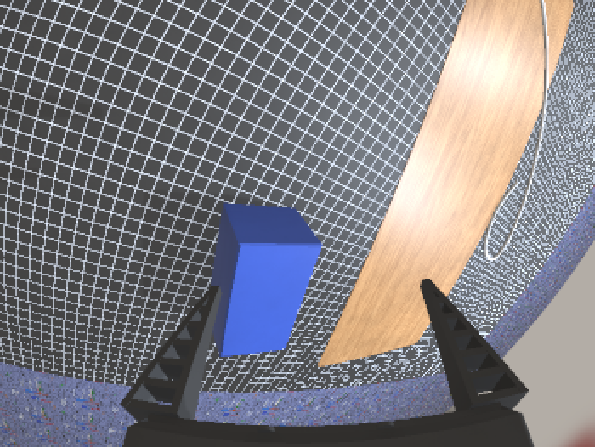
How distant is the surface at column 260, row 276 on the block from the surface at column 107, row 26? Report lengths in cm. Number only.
19.4
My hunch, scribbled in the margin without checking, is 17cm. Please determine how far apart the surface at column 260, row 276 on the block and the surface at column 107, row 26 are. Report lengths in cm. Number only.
19.4
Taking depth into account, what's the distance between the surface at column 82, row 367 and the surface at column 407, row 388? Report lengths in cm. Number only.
279.8
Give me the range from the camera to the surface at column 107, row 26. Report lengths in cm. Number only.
14.6
